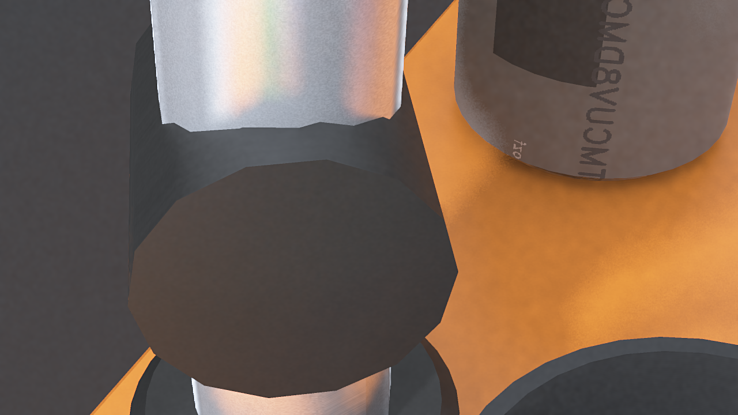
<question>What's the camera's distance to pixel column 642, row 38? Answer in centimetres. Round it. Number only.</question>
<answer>33</answer>
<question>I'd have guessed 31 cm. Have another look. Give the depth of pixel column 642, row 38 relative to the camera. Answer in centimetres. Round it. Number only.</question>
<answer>33</answer>
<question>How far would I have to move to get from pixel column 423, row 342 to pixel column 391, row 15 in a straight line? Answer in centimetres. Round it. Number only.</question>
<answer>11</answer>
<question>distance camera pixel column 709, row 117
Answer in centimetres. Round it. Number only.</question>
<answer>37</answer>
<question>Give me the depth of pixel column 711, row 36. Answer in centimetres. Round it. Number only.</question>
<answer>34</answer>
